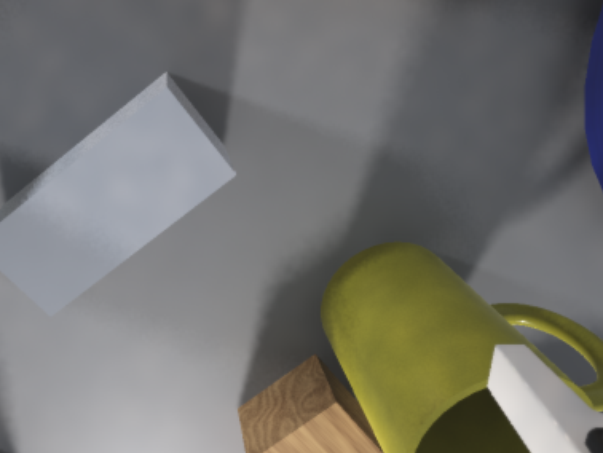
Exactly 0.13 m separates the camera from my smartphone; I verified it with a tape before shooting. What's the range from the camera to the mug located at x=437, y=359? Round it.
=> Looks like 0.2 m.
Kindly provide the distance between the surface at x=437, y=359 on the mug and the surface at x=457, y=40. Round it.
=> Somewhere around 0.14 m.
